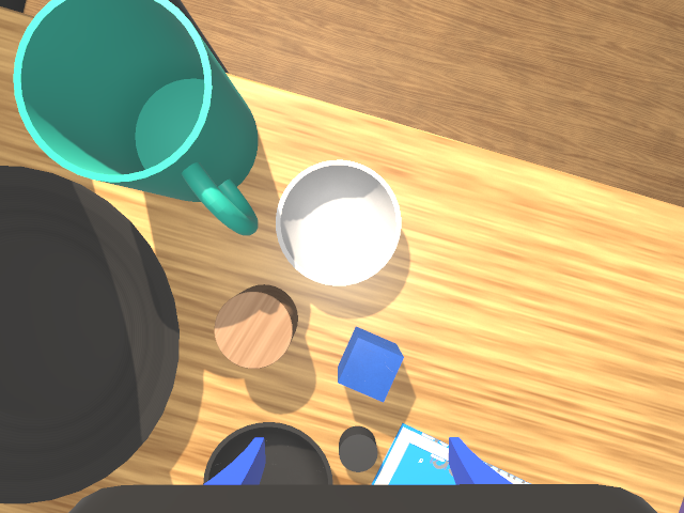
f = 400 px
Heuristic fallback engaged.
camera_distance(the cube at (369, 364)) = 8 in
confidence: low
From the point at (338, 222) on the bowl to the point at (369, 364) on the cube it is 4 in.
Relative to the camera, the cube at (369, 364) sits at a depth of 9 in.
